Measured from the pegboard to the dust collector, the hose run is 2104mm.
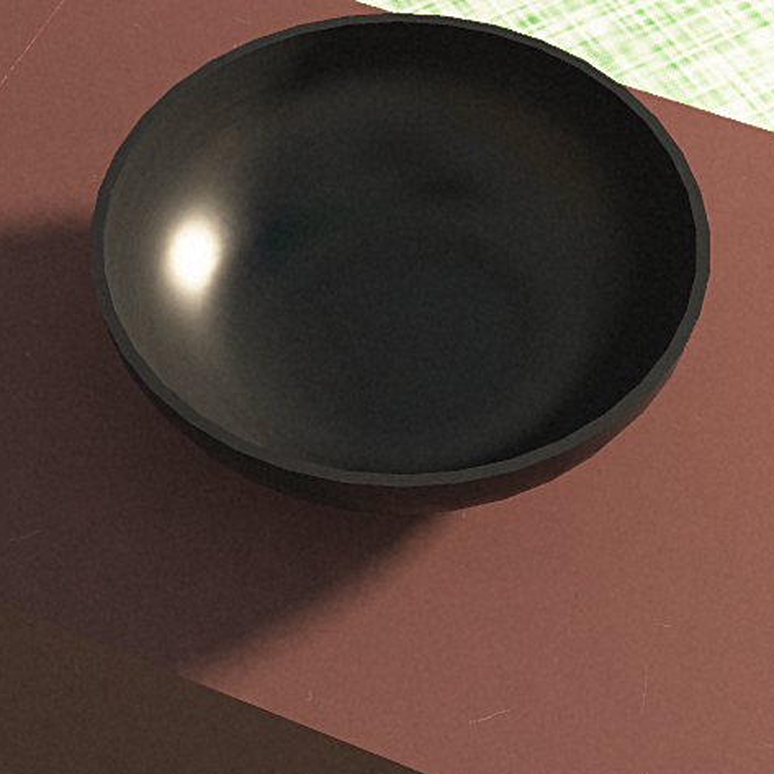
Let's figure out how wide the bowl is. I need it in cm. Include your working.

Distance ≈ 51.0 cm
Opposite edges: (92, 264), (709, 264)
Apparent span = 709 - 92 = 617 px
Focal length ≈ 2320 px
True span = distance * apparent span / focal length = 51.0 * 617 / 2320 = 13.6 cm
